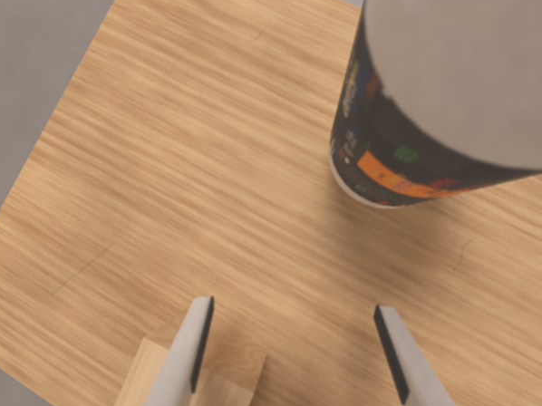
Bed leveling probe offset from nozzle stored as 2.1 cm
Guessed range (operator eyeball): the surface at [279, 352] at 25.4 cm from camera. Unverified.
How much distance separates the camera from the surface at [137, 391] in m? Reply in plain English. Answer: Its depth is about 0.127 meters.
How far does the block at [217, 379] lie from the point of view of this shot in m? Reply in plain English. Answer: About 0.124 meters from the camera.
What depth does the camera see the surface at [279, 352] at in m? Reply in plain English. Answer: Approximately 0.167 meters.
